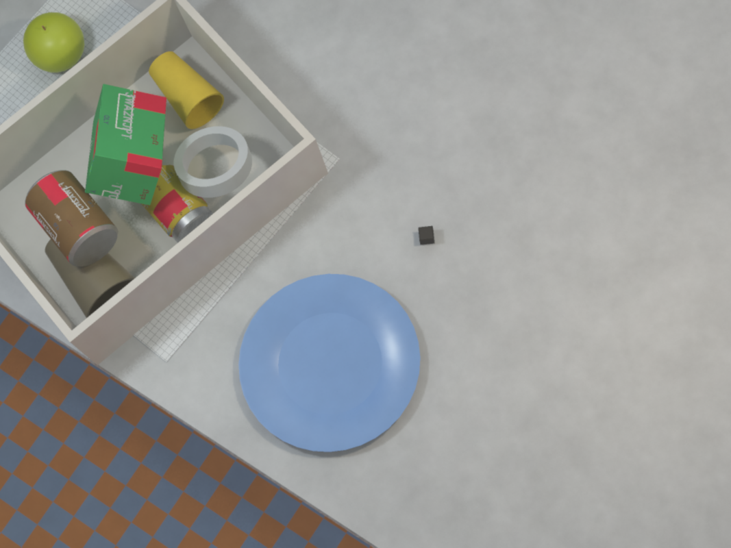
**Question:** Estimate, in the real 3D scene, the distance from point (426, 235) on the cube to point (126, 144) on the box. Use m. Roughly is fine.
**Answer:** Approx. 0.4 m.

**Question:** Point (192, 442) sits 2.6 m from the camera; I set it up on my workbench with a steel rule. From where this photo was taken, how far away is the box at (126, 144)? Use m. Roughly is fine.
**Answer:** Approx. 1.8 m.

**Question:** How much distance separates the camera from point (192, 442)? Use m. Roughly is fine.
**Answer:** 2.6 m.

